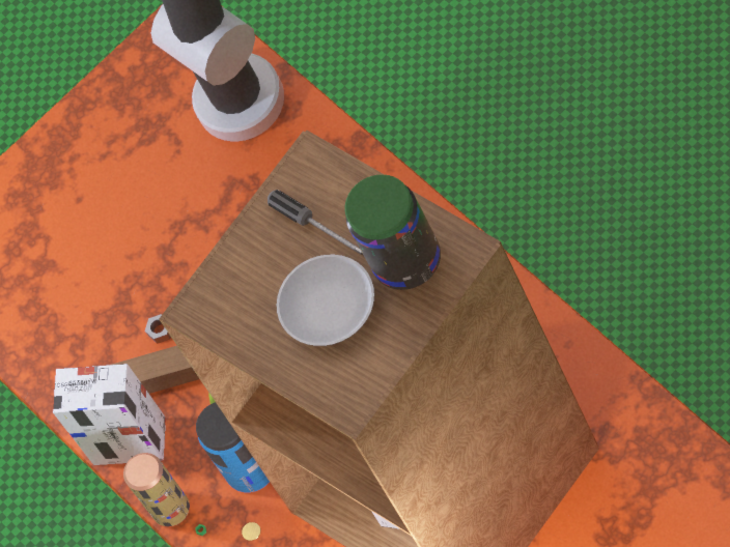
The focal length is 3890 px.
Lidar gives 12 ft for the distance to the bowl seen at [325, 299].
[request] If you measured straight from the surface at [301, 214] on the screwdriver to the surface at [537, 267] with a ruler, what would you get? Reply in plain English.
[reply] It comes to 4.1 ft.
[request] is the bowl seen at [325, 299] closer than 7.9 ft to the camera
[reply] No.
